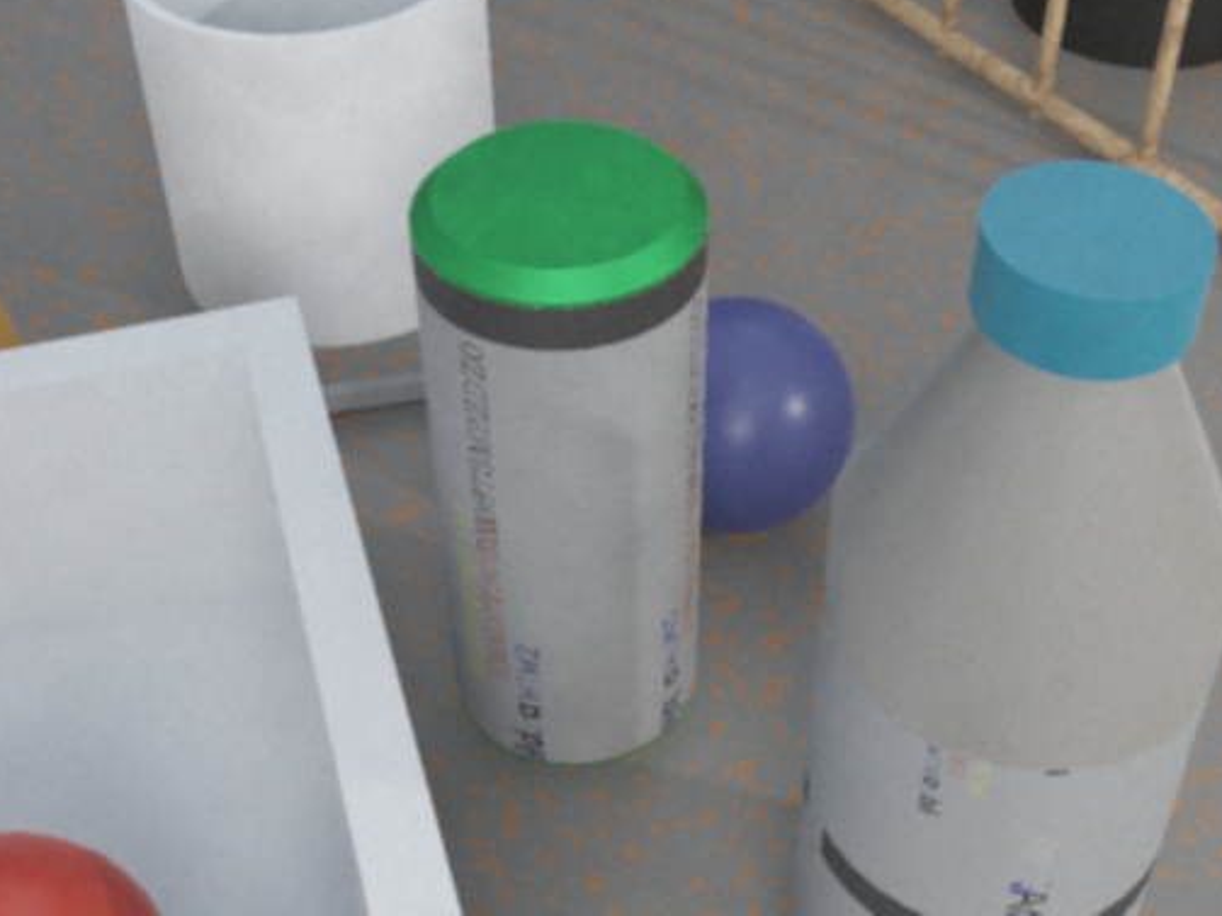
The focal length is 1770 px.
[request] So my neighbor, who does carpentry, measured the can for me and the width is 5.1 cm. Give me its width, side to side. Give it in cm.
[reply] 5.1 centimeters.
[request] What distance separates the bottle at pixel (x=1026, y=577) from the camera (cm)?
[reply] 23.7 centimeters.
